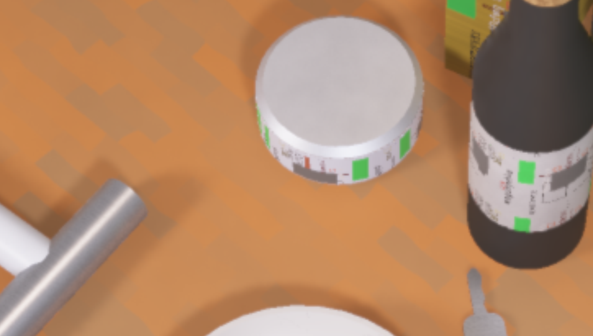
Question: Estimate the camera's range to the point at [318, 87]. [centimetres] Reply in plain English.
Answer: The camera is separated from the point at [318, 87] by 128.4cm.

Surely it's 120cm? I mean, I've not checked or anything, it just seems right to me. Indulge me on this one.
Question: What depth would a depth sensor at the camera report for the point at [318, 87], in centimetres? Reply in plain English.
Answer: Along the camera's viewing axis, the point at [318, 87] is 128.4cm out.

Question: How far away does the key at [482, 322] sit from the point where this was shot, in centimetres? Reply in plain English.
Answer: The range from the camera to the key at [482, 322] is 125.1cm.

